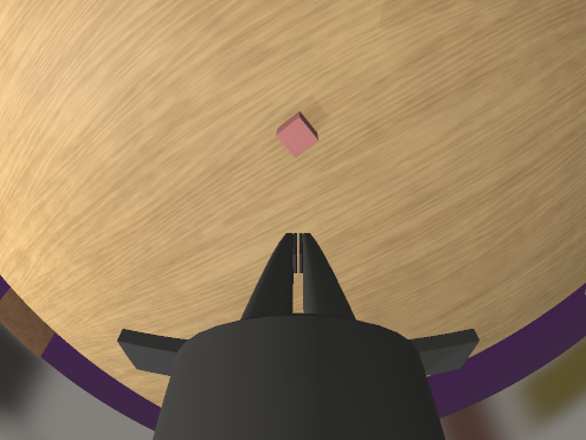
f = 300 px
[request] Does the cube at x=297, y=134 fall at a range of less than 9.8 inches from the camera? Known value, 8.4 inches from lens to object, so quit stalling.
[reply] yes
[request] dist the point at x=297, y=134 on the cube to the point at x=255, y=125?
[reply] 1.7 inches
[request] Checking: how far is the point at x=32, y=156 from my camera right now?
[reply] 9.7 inches
